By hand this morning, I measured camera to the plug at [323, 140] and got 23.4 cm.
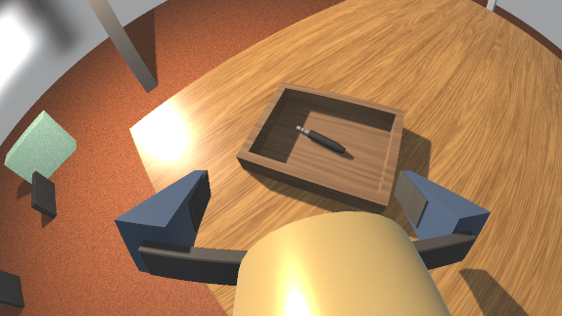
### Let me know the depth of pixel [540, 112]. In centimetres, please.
21.5

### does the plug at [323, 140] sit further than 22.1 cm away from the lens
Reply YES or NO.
YES

